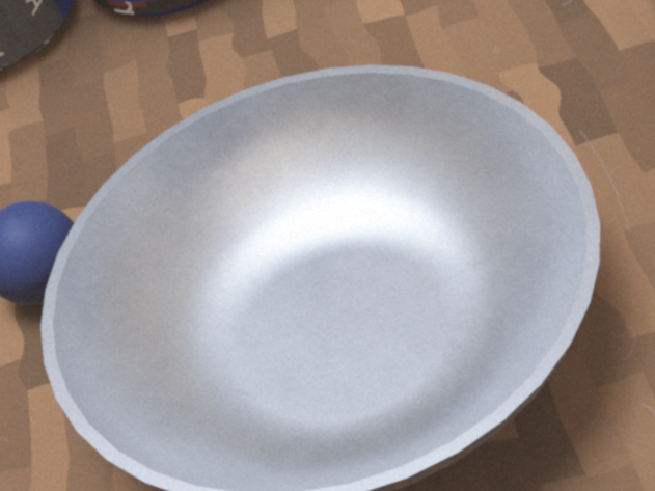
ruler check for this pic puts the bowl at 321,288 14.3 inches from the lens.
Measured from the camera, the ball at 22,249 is 14.5 inches away.
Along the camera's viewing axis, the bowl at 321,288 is 14.3 inches out.
